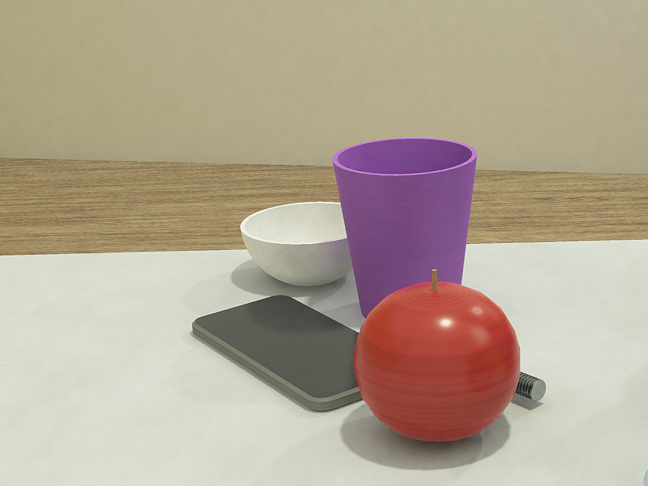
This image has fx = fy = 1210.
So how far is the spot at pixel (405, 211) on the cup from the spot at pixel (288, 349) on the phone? About 10.5 cm
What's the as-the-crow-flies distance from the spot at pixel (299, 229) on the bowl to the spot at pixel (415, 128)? About 265.8 cm
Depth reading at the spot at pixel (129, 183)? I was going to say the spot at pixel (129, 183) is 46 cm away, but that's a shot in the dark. About 354.3 cm
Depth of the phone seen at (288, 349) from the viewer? About 70.1 cm
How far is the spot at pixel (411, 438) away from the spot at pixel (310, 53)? About 298.3 cm
